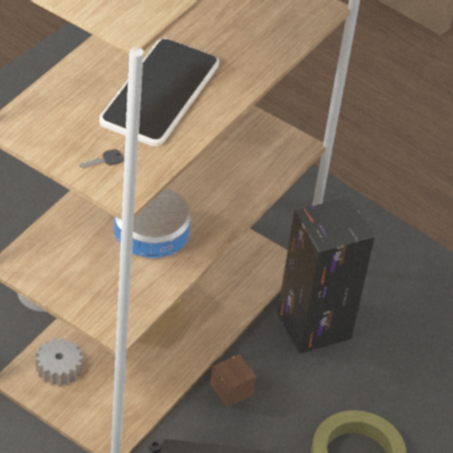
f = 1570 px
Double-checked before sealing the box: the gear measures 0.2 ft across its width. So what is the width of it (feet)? 0.2 ft.
